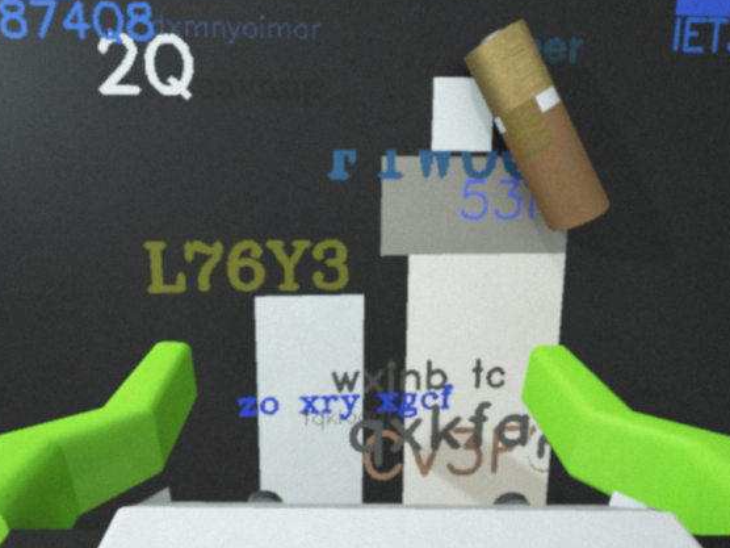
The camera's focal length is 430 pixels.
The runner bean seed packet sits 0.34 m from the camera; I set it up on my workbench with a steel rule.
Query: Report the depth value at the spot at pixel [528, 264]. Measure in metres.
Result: 0.18 m
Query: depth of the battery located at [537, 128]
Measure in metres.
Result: 0.15 m
